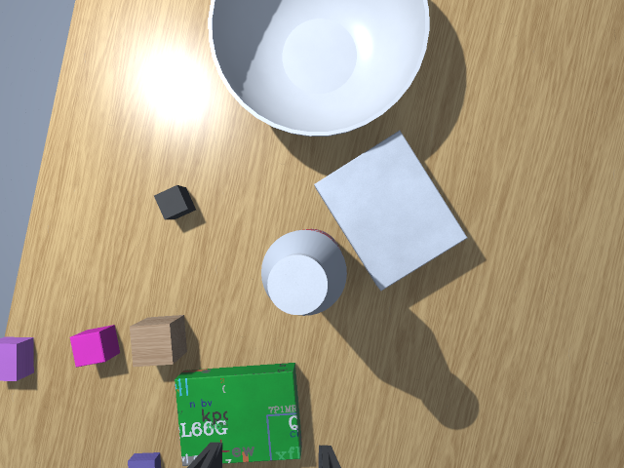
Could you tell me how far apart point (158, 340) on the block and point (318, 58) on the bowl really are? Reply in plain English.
The distance is about 28.2 centimetres.
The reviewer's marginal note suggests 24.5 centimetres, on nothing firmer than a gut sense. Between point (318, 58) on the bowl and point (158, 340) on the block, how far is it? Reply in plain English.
approx 28.2 centimetres
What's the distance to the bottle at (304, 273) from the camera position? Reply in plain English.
About 20.3 centimetres from the camera.
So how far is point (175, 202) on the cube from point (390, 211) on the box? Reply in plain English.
That's roughly 18.4 centimetres.
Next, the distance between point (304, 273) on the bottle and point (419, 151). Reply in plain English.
approx 21.5 centimetres
